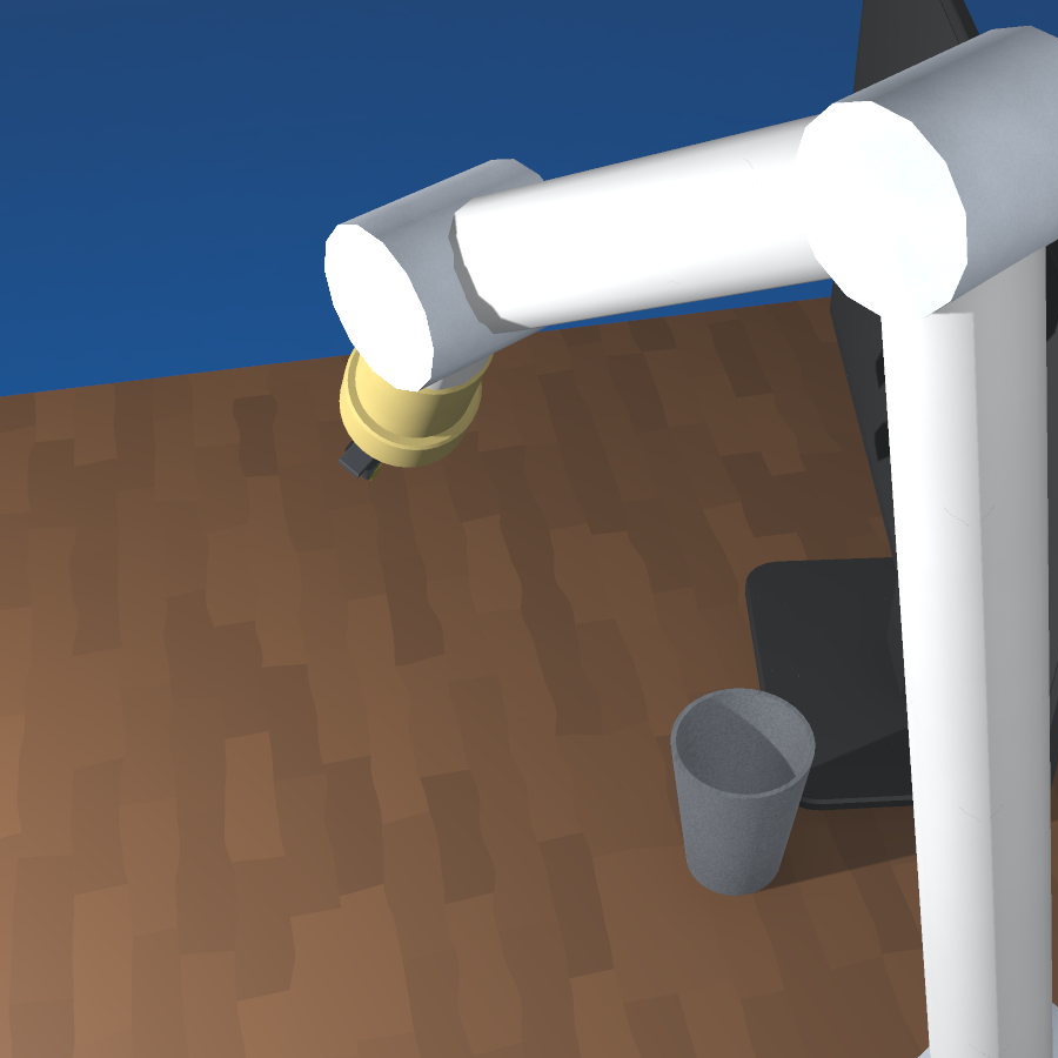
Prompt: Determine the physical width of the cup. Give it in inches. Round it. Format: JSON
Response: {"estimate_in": 3}

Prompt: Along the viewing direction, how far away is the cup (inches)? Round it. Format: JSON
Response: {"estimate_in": 41}

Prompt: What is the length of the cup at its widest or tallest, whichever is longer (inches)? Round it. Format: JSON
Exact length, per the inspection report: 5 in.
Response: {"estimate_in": 5}

